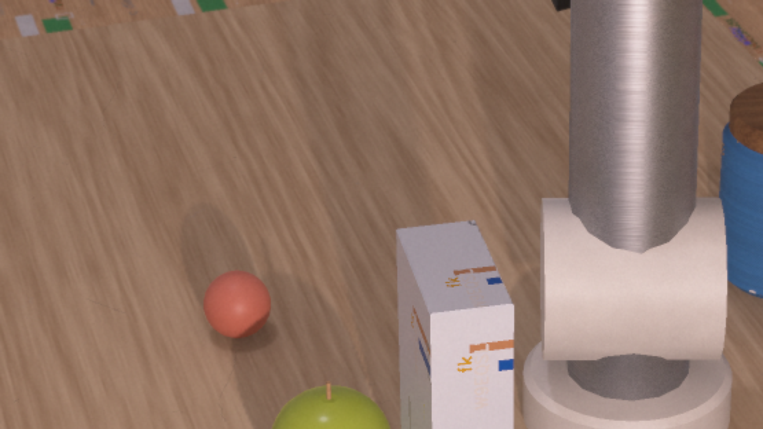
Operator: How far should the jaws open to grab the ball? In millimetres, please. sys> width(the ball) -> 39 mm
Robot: 39
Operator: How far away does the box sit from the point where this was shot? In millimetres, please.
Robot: 1174
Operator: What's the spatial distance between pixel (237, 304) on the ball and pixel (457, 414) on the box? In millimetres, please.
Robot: 300
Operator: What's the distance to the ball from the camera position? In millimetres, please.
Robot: 1440
